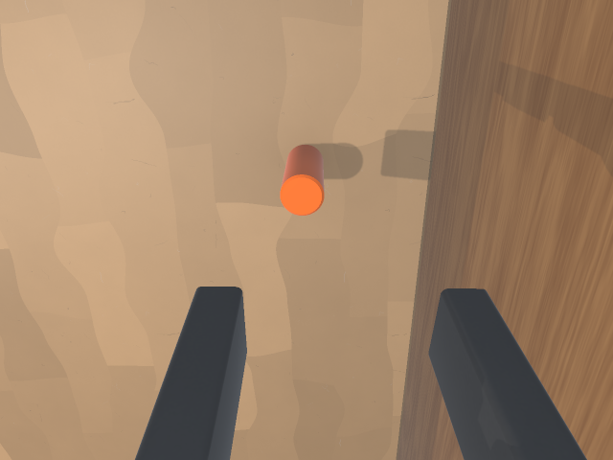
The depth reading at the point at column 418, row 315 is 97.8 cm.
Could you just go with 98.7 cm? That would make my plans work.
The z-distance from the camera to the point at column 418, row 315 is 97.8 cm.
